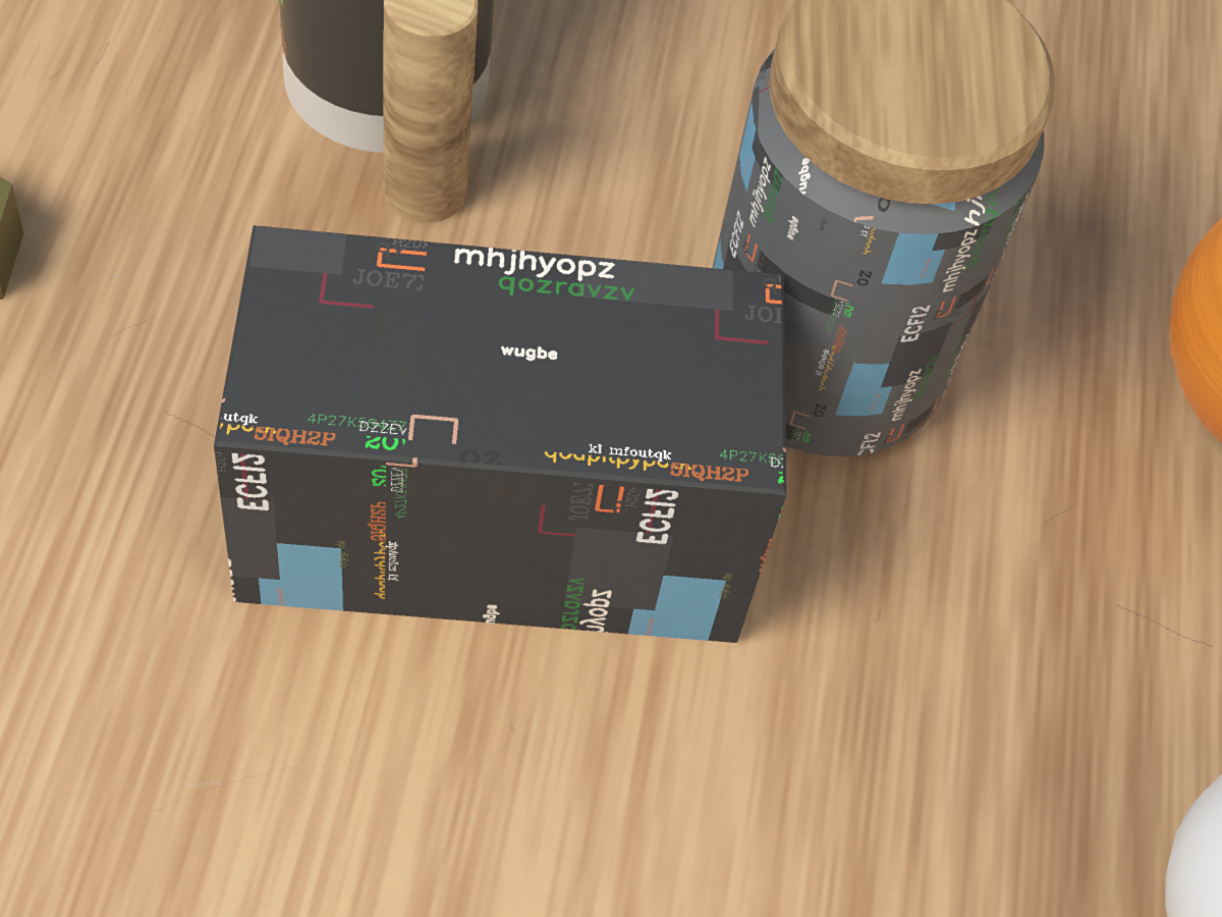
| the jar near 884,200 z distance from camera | 16.8in |
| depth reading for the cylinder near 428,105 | 19.6in |
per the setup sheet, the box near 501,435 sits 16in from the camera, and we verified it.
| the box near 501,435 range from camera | 16in |
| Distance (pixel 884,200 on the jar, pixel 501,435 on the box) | 3.7in |
